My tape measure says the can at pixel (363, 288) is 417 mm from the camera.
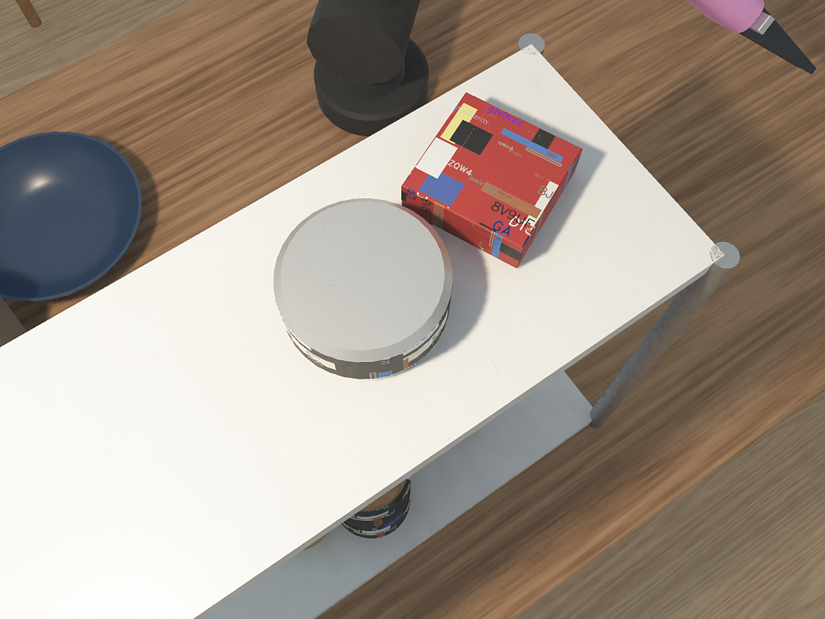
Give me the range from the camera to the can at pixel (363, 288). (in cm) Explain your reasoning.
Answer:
Depth = 41.7 cm (from the question)
Answer: 41.7 cm
